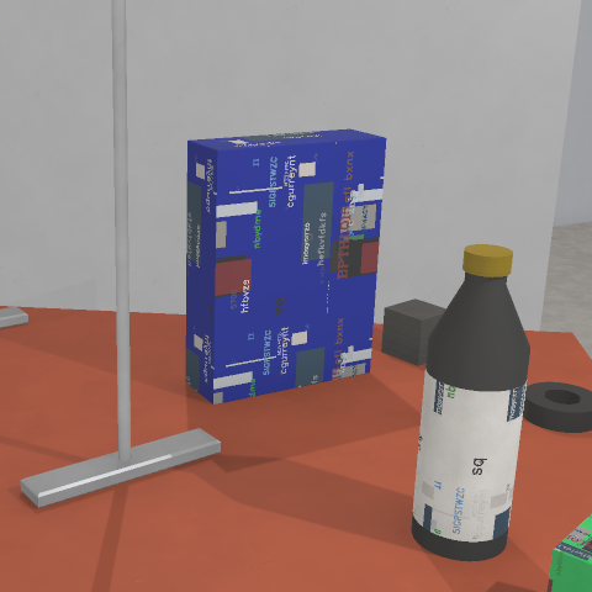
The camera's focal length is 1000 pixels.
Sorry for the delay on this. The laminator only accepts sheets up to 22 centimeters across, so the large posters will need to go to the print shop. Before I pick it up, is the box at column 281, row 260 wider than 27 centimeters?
No.
